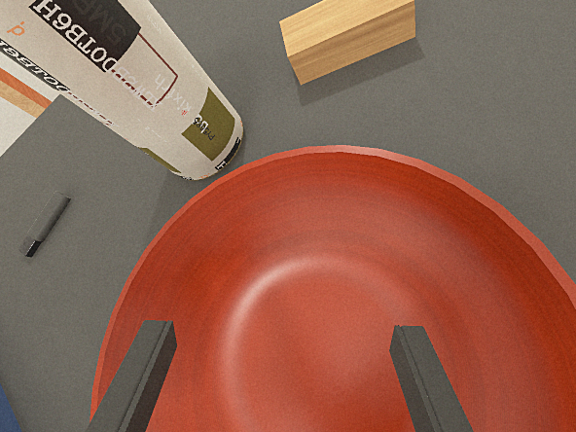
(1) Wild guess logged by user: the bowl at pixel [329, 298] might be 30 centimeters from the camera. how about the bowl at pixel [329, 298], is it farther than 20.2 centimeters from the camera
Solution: no
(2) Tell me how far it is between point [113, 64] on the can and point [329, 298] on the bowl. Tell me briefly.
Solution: Roughly 12.4 centimeters in a straight line.
